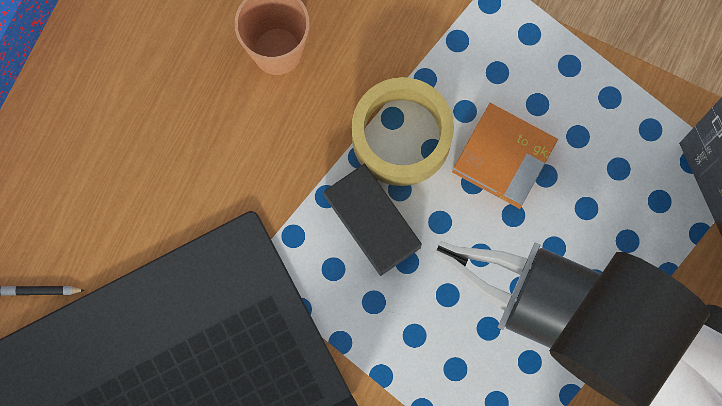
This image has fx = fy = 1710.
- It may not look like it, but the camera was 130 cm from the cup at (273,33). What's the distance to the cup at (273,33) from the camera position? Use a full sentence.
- Along the camera's viewing axis, the cup at (273,33) is 130 cm out.
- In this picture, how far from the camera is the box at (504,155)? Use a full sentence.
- The box at (504,155) sits 127 cm from the camera.
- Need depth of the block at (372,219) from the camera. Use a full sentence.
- Along the camera's viewing axis, the block at (372,219) is 125 cm out.
